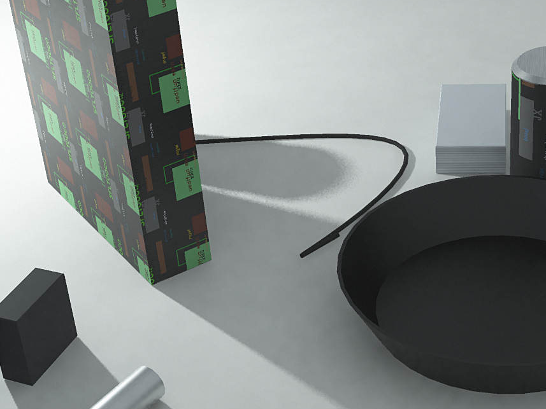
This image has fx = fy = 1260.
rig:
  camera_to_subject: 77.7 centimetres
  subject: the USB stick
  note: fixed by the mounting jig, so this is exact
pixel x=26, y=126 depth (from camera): 126.5 centimetres
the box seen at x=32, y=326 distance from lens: 90.6 centimetres
